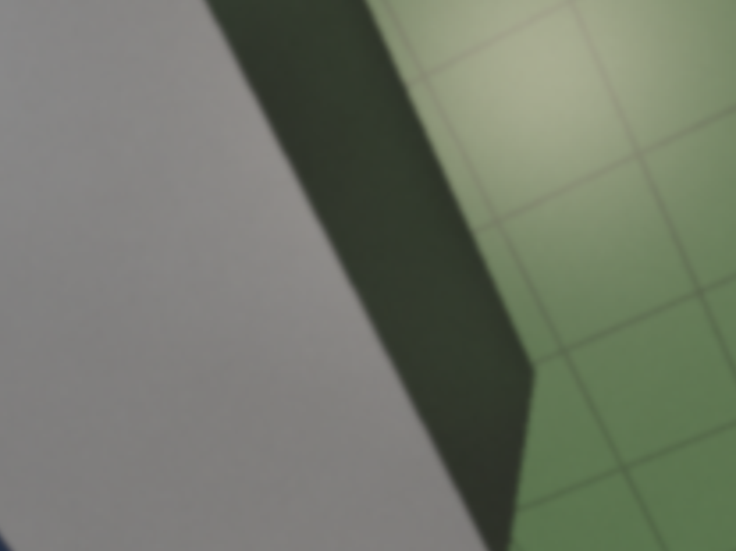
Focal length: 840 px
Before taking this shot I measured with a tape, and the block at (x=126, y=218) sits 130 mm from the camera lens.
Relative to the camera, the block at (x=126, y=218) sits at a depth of 130 mm.
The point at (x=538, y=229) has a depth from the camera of 207 mm.
